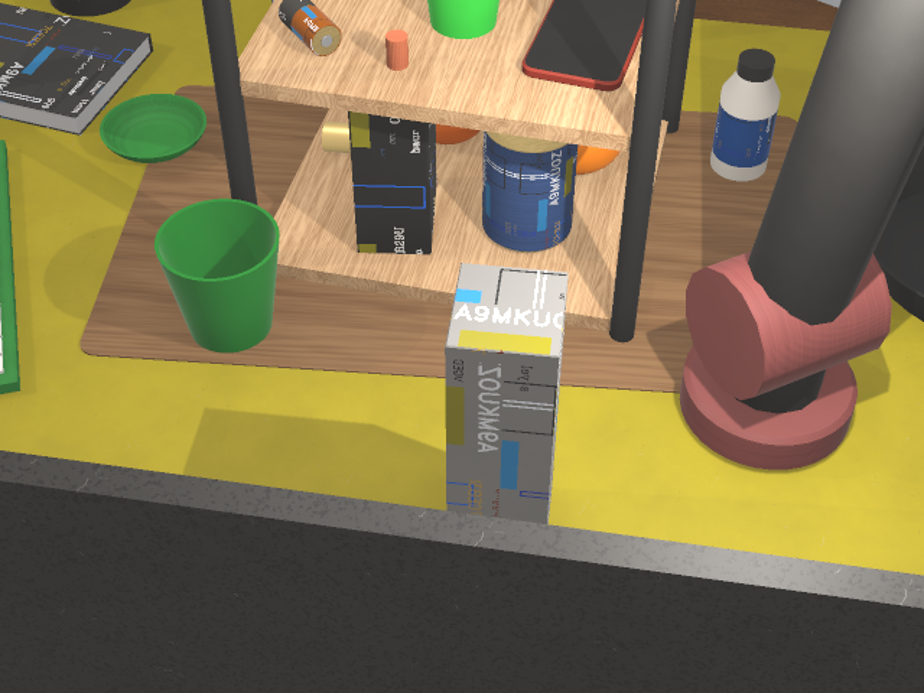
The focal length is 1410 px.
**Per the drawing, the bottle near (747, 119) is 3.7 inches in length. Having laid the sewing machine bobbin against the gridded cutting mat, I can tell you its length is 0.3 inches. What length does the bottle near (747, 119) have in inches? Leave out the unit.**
3.7

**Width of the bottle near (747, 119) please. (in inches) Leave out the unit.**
1.5

